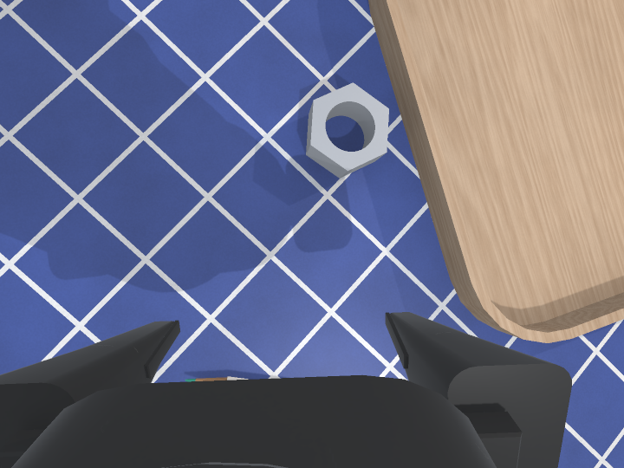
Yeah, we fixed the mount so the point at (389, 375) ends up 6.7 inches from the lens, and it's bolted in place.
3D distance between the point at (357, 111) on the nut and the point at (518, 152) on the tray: 3.2 inches
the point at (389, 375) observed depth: 6.7 inches
